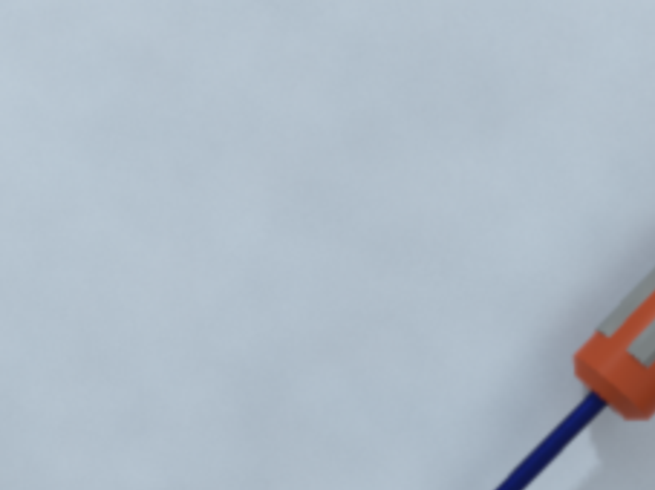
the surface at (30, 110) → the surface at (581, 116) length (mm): 122
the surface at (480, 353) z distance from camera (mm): 229
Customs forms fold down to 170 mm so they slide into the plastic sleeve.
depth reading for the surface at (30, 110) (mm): 219
